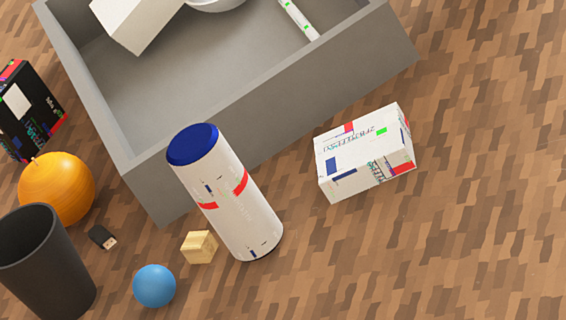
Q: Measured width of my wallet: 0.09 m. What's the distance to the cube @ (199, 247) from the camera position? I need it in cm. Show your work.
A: Physical span ≈ 3.0 cm
Edges: (185, 240), (213, 254)
Span in pixels = sqrt((213 - 185)^2 + (254 - 240)^2) = 31 px
Focal length ≈ 2090 px
Depth = focal length * physical span / span in pixels = 2090 * 3.0 / 31 = 202.3 cm
